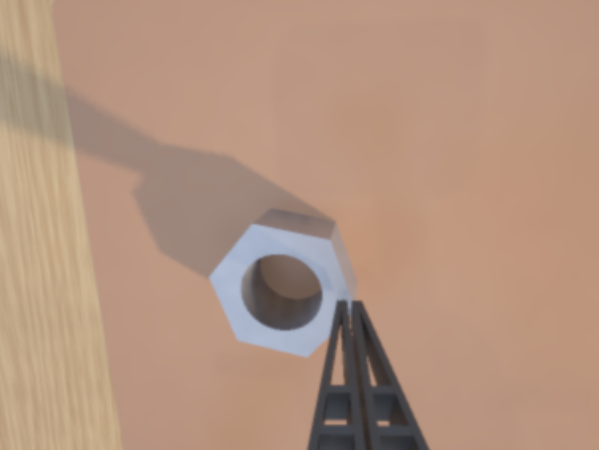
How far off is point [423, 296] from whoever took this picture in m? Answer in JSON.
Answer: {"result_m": 0.116}
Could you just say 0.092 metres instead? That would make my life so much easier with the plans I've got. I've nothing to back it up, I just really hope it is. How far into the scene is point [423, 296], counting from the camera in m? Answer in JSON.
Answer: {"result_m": 0.116}
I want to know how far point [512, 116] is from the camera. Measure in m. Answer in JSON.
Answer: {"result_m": 0.097}
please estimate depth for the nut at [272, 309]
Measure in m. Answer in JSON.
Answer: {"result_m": 0.115}
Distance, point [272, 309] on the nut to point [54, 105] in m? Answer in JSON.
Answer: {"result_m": 0.101}
